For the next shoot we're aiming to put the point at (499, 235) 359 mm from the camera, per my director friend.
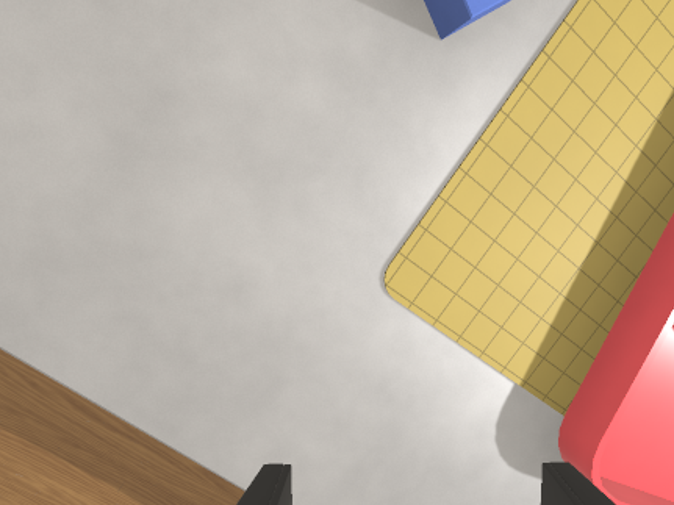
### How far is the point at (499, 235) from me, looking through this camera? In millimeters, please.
264 mm

